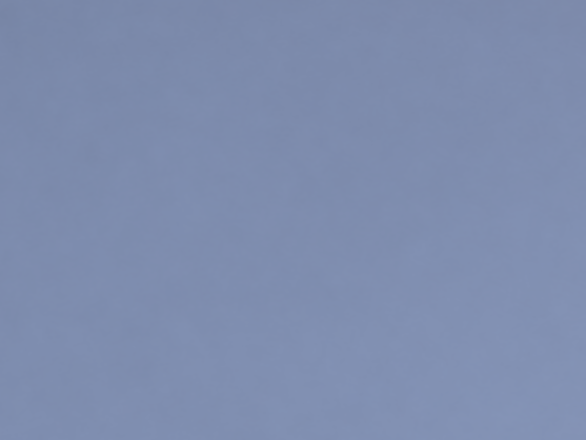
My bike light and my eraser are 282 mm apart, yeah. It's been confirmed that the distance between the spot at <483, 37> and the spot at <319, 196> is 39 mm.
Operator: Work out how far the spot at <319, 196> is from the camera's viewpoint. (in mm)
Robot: 432
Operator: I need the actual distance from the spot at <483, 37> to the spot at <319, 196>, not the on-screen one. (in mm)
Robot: 39
